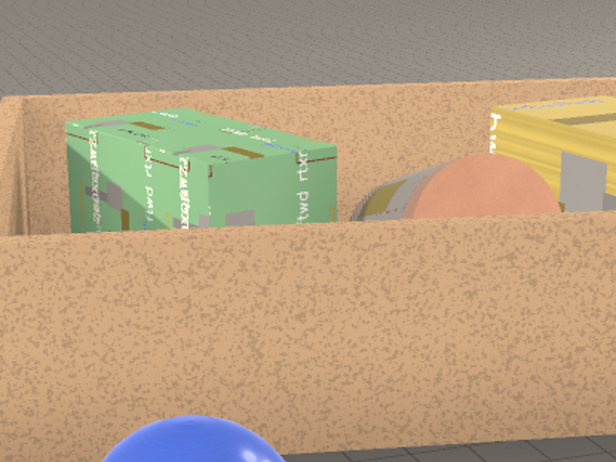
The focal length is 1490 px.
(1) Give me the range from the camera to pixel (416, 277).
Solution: Depth: 47.9cm.
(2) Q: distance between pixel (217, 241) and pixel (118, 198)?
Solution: I get 19.1cm.
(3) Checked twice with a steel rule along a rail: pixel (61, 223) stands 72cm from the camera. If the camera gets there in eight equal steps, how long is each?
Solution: That would be 9cm.
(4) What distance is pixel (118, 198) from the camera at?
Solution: The camera is 62.1cm from pixel (118, 198).
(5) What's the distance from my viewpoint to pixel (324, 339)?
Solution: That's 45.9cm.
